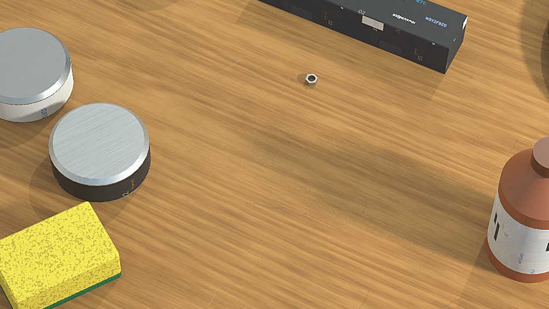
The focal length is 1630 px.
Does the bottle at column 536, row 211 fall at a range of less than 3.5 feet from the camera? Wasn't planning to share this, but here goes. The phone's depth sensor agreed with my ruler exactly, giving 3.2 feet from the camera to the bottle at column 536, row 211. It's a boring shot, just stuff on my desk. Yes.
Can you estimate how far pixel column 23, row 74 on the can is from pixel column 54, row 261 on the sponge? 0.5 feet.
